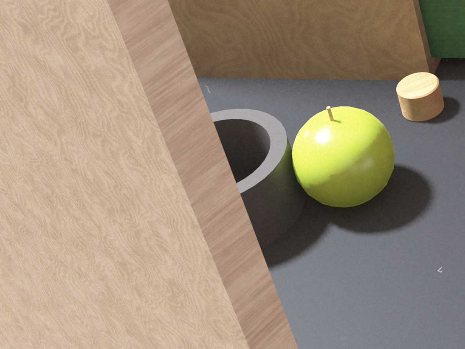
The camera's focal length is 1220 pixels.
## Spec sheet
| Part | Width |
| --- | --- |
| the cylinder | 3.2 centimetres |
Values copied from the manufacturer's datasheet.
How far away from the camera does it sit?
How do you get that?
True size ~ 3.2 cm (your figure)
Edges: (399, 102), (441, 91)
Size in pixels = sqrt((441 - 399)**2 + (102 - 91)**2) = 43 px
Distance = focal length * true size / size in pixels = 1220 * 3.2 / 43 = 90.8 cm
